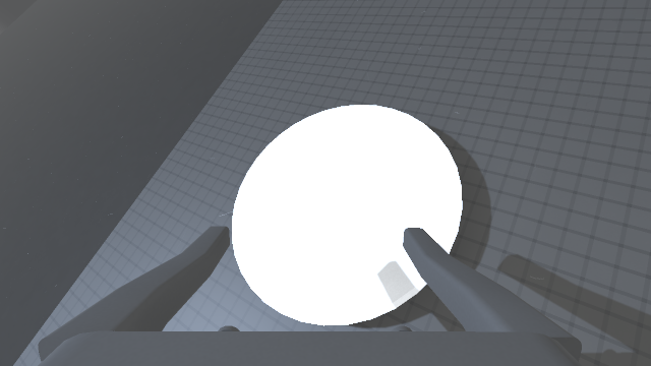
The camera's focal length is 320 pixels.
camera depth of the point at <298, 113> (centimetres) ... 28.7
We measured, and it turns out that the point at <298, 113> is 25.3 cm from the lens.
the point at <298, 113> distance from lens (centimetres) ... 25.3
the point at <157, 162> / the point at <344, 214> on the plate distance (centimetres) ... 115.7
